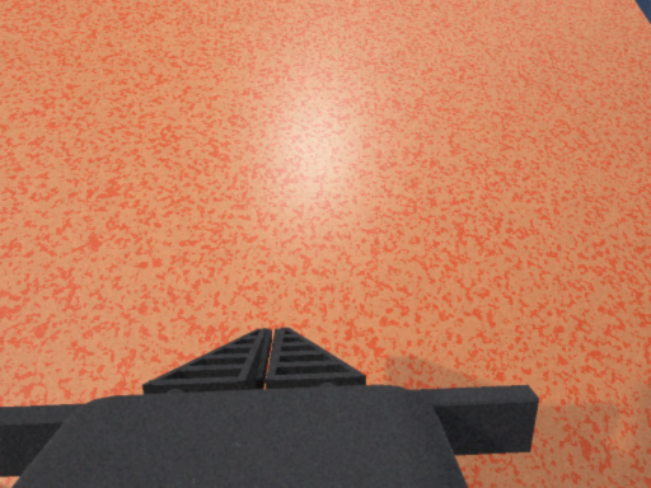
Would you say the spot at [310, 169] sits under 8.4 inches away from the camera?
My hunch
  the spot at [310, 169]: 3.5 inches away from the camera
nope

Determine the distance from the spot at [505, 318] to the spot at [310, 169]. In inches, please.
about 6.1 inches

